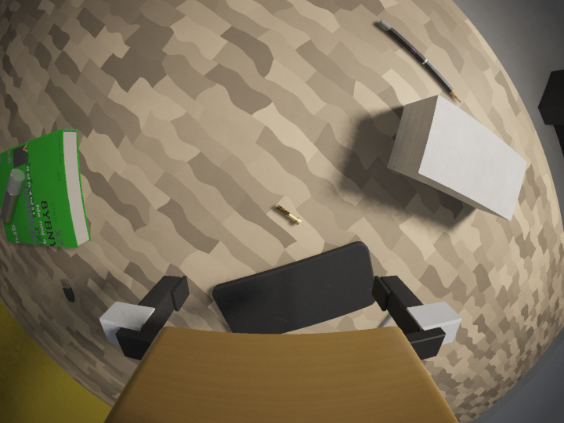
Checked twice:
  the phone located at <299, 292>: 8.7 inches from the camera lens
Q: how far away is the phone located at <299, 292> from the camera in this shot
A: 8.7 inches
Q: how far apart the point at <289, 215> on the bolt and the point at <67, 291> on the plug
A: 11.9 inches
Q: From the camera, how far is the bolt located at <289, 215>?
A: 8.1 inches
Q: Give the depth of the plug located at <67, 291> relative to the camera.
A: 8.7 inches
